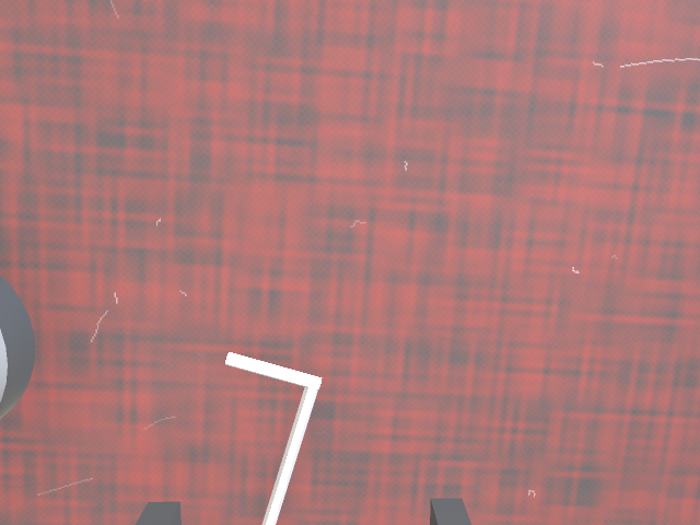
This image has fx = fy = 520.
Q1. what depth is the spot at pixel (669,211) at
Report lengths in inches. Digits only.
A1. 6.7

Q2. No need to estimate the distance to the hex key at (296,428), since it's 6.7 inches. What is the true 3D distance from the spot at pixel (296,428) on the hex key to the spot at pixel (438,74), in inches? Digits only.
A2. 4.8

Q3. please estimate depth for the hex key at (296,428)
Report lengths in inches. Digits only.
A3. 6.7

